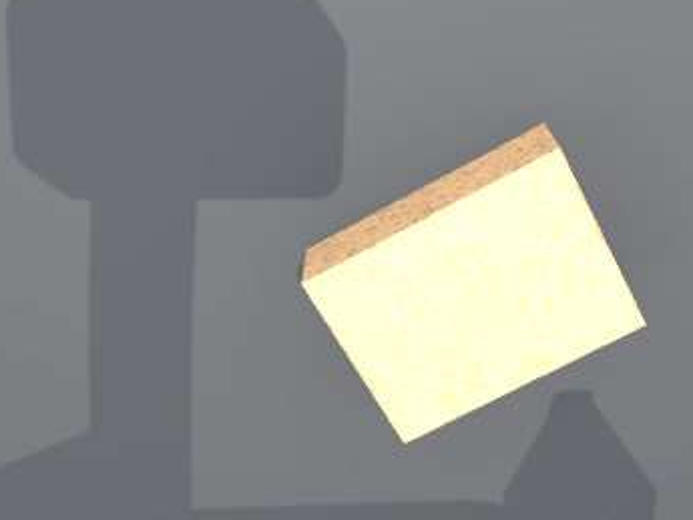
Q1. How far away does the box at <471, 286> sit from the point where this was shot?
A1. The box at <471, 286> is at a depth of 231 mm.

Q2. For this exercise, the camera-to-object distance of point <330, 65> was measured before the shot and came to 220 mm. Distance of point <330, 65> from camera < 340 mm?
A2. yes

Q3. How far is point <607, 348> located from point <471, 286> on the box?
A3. The vector from point <471, 286> on the box to point <607, 348> has a length of 48 mm.

